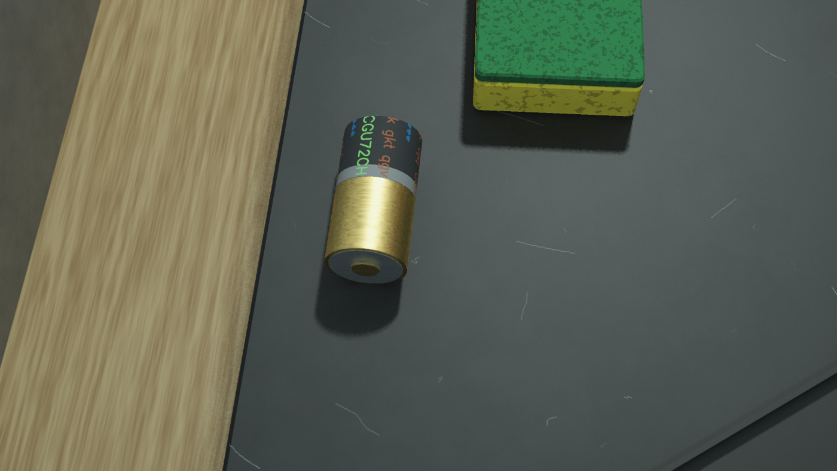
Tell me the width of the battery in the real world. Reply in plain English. Maybe 3.2 cm.
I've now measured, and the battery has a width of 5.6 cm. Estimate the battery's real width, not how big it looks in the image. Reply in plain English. 5.6 cm
